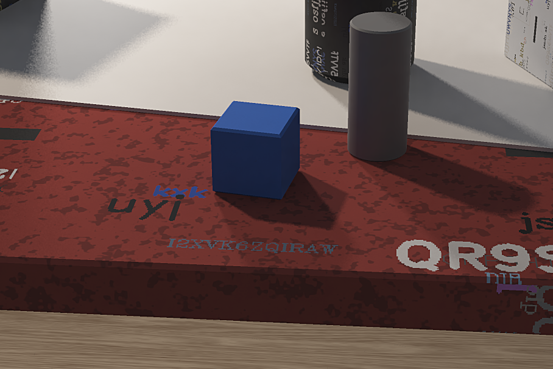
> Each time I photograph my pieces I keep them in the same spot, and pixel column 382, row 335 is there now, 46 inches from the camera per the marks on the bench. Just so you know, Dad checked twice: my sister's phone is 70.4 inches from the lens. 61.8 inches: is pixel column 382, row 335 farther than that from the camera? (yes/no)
no
